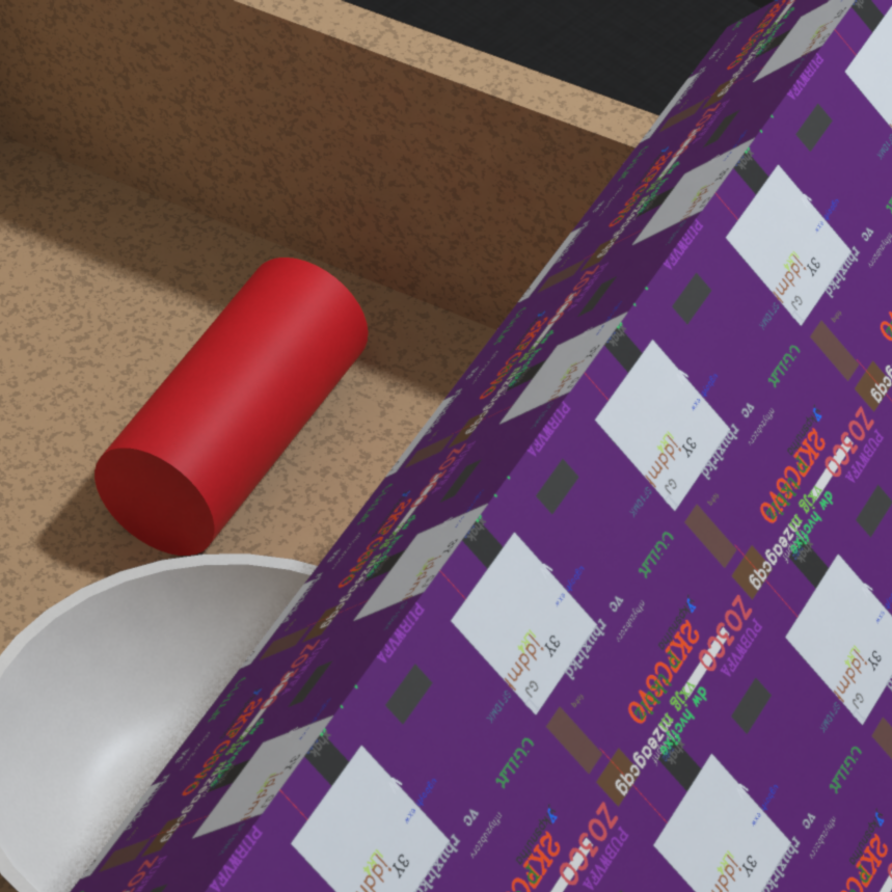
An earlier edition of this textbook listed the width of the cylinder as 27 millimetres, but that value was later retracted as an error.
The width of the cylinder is 31 millimetres.
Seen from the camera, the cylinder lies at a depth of 820 millimetres.
